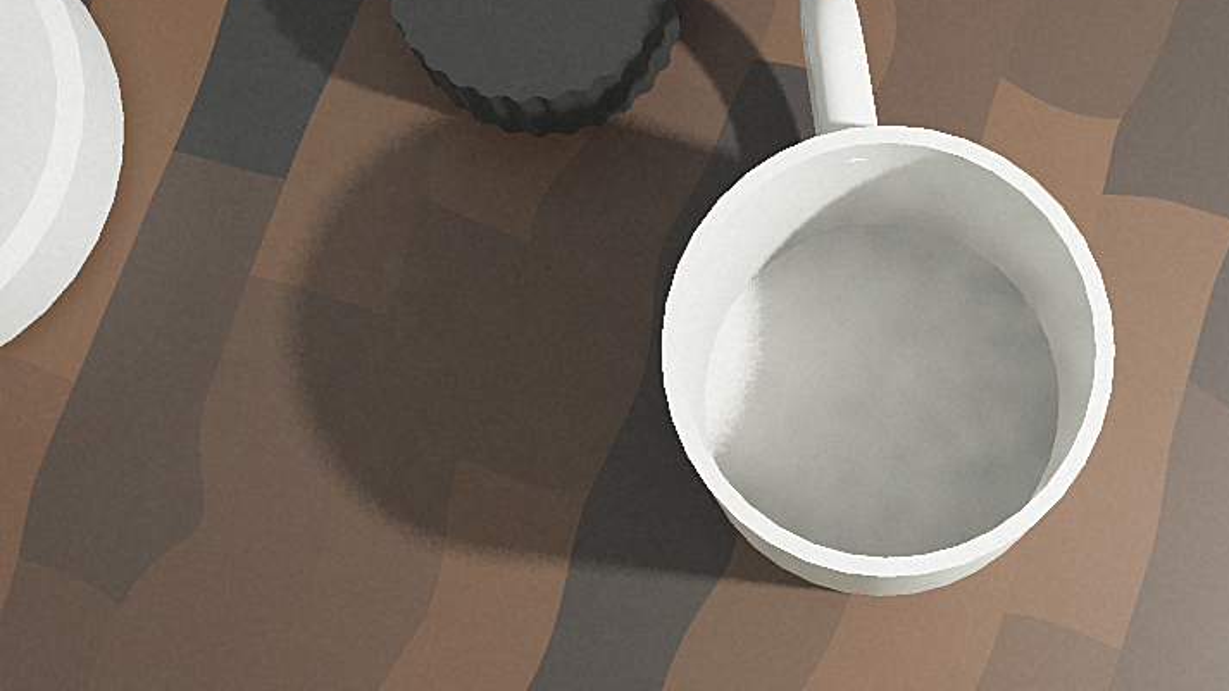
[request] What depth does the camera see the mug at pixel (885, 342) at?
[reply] ~49.5 cm
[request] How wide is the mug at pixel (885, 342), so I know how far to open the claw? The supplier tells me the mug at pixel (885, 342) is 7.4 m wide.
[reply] That 7.4 m doesn't fit this picture. I'd estimate 7.4 cm.
